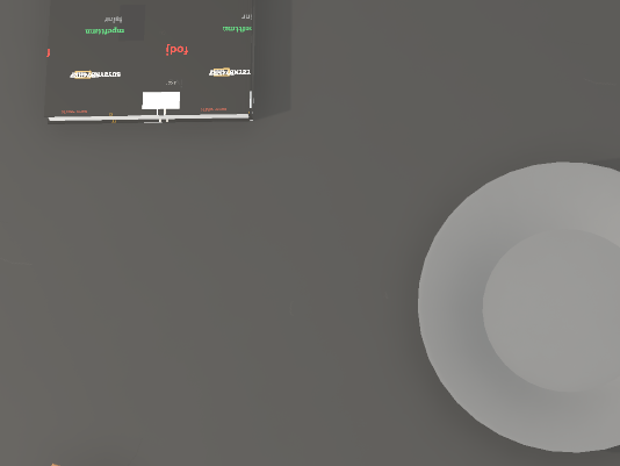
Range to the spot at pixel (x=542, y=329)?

1213mm

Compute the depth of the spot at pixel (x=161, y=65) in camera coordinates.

1274mm

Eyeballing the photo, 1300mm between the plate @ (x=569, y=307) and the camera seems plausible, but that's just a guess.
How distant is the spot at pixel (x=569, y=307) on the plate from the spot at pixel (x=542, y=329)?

22mm

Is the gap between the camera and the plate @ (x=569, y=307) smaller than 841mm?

no

